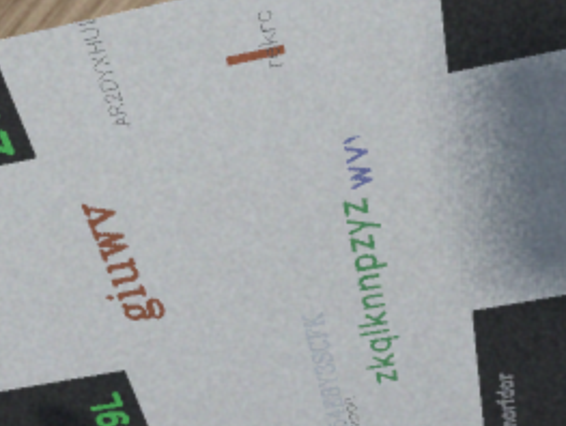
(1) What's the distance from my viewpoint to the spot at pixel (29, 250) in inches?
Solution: 5.9
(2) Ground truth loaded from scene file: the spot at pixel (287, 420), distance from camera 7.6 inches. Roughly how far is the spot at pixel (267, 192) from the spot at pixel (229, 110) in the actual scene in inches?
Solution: 0.7
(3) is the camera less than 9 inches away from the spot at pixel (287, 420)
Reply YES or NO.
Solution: YES
